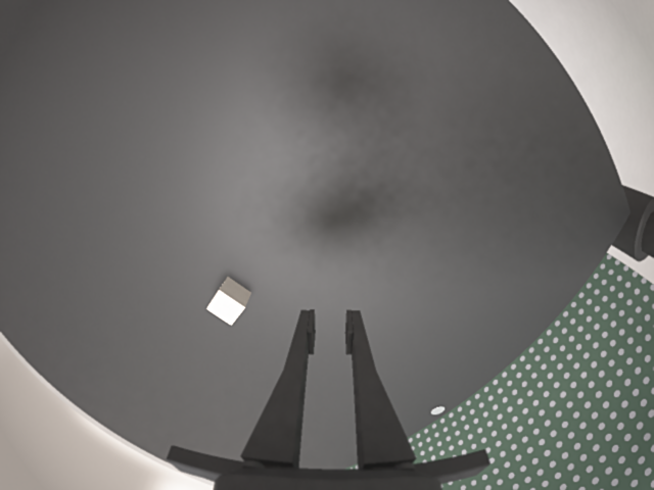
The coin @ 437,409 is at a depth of 28.6 cm.
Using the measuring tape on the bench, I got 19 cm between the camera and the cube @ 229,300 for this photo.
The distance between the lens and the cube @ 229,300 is 19 cm.
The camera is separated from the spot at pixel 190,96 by 15.4 cm.
